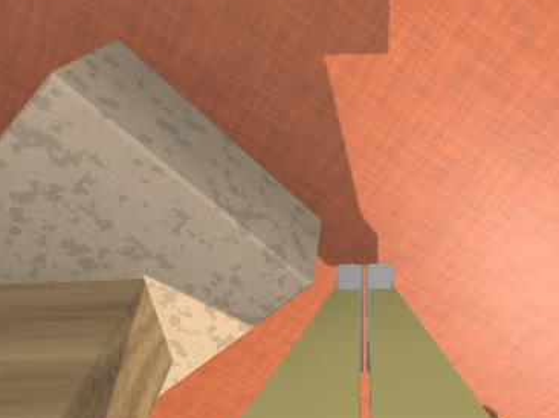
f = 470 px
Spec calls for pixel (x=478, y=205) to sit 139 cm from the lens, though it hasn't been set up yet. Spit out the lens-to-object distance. Looks like 12 cm.
